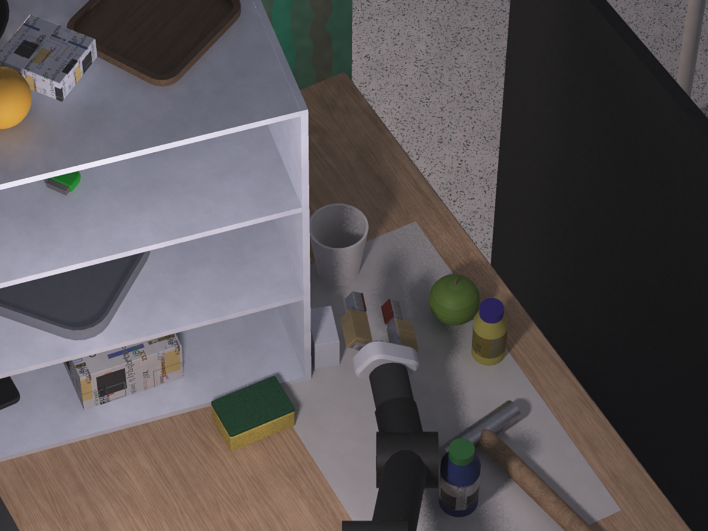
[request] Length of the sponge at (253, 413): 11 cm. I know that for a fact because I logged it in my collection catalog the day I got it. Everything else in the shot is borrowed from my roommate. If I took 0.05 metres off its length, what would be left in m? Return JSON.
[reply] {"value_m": 0.06}
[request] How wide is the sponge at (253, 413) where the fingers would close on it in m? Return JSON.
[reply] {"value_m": 0.08}
